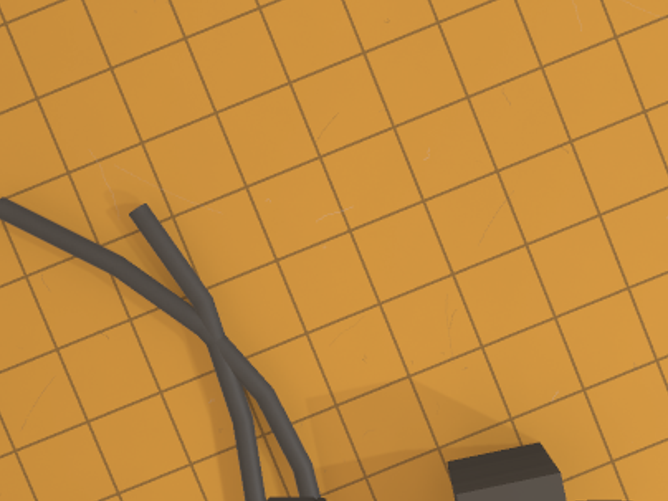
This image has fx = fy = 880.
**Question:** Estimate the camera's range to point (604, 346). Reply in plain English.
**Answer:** Relative to the camera, point (604, 346) sits at a depth of 27 centimetres.

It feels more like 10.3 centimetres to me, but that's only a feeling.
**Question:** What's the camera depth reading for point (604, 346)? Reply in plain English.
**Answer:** The z-distance from the camera to point (604, 346) is 27 centimetres.

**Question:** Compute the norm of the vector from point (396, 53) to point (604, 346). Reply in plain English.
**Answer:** The segment joining point (396, 53) and point (604, 346) has a length of 11 centimetres.

